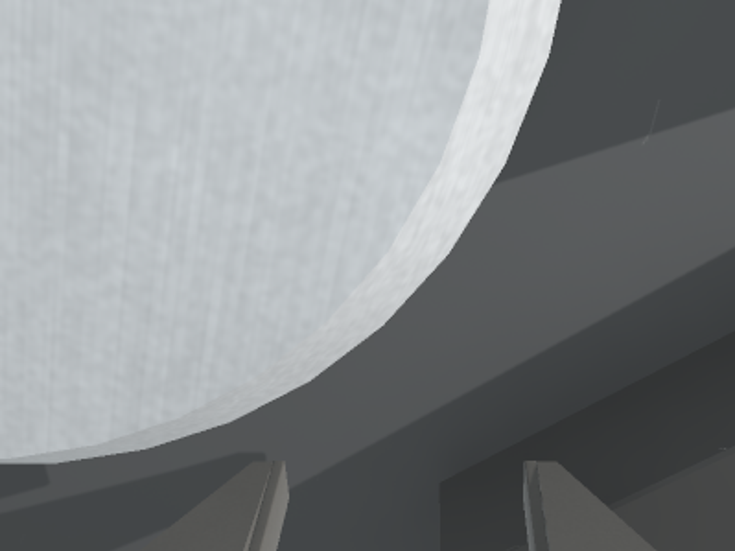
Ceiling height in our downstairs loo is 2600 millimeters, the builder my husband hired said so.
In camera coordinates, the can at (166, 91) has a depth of 39 millimeters.
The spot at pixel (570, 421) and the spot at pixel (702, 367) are 32 millimeters apart.
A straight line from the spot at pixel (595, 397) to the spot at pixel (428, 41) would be 158 millimeters long.
